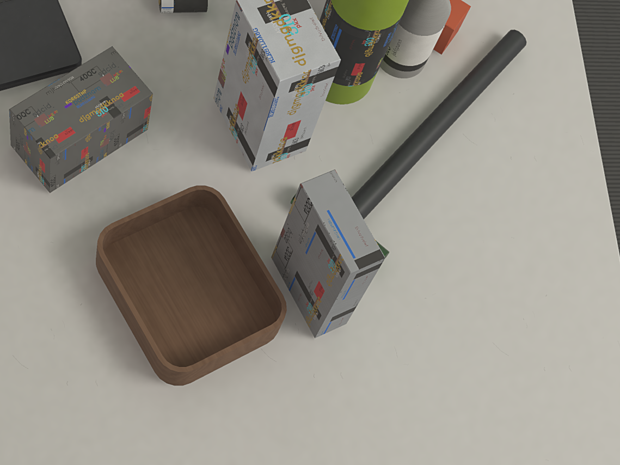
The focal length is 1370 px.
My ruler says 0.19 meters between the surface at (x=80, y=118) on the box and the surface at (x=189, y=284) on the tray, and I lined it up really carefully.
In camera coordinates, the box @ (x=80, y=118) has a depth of 1.3 meters.
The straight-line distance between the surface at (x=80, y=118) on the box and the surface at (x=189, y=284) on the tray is 0.19 meters.
